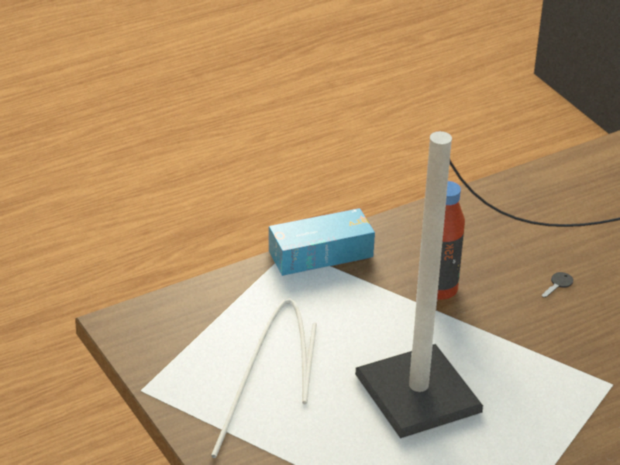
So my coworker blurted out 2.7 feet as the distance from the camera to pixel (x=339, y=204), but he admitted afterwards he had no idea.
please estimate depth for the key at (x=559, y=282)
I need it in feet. 7
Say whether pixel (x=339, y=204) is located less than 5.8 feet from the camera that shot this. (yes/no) No
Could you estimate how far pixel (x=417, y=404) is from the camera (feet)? 6.3
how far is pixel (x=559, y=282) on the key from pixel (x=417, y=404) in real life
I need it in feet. 1
